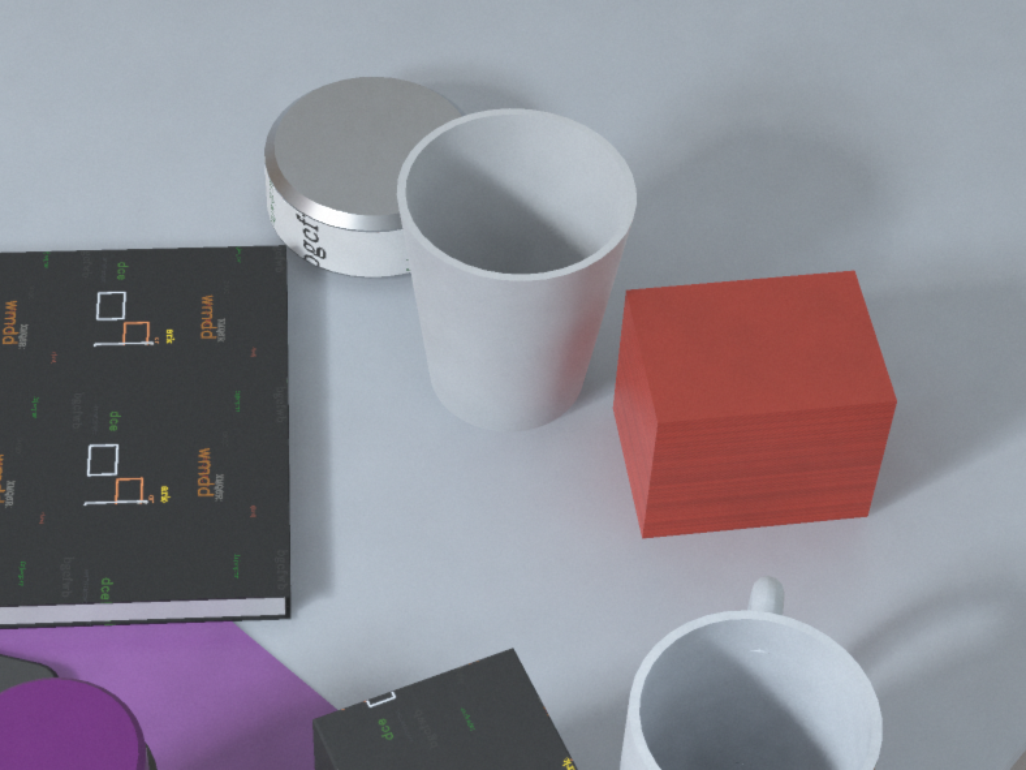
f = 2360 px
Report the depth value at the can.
912mm or so.

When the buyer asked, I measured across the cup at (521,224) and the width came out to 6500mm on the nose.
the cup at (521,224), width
It looks closer to 76mm, so I'd double-check that 6500mm.

